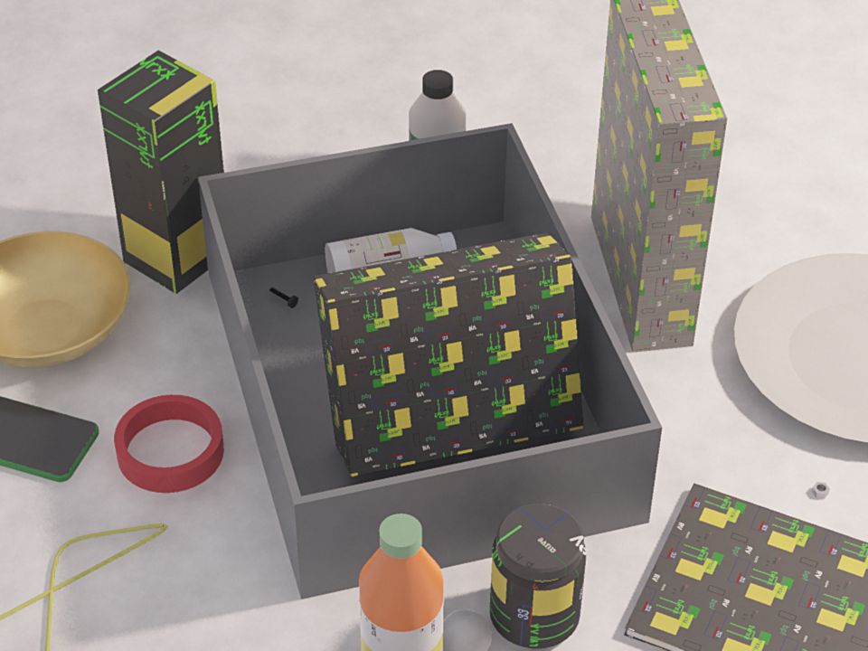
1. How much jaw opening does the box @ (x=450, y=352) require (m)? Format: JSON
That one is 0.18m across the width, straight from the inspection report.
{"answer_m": 0.18}
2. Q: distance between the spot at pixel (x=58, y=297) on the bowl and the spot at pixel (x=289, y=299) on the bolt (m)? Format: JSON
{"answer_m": 0.18}
